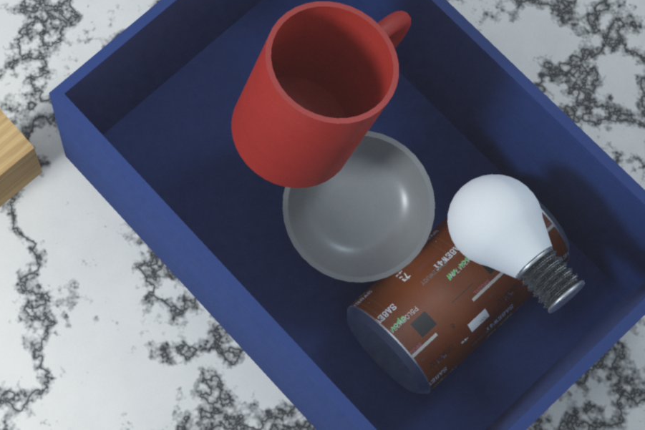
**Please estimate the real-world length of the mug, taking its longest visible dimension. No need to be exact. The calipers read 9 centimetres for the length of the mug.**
The answer is 9 centimetres.

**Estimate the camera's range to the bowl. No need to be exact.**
Depth: 68 centimetres.

